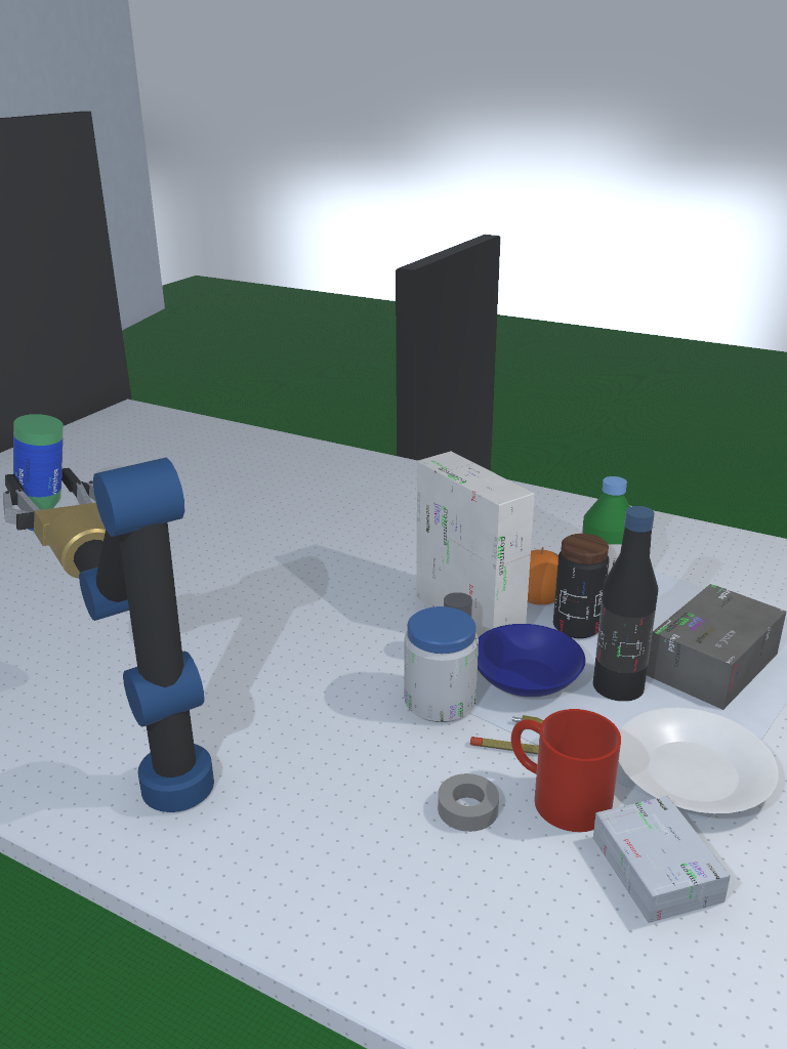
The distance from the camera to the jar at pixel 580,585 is 116.9 cm.
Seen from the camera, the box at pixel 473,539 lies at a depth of 115.3 cm.
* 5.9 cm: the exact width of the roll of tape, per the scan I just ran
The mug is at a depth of 88.4 cm.
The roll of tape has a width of 5.9 cm.
